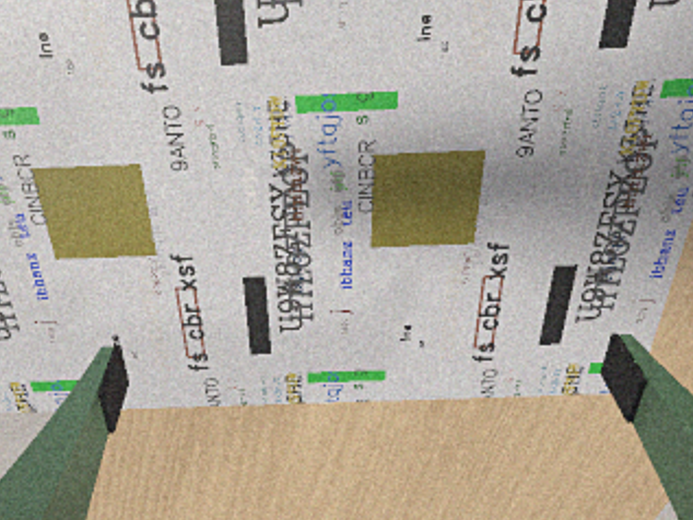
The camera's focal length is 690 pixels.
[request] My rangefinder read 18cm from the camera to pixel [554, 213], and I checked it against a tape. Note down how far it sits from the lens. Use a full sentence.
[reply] The range from the camera to pixel [554, 213] is 18cm.
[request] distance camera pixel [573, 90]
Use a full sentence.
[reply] Pixel [573, 90] sits 16.4cm from the camera.
